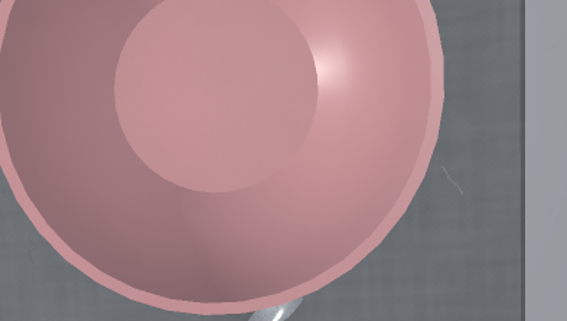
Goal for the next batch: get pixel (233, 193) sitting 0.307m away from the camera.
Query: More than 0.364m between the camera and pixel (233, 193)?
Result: no
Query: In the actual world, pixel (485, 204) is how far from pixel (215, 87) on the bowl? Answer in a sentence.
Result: The segment joining pixel (215, 87) on the bowl and pixel (485, 204) has a length of 0.084m.
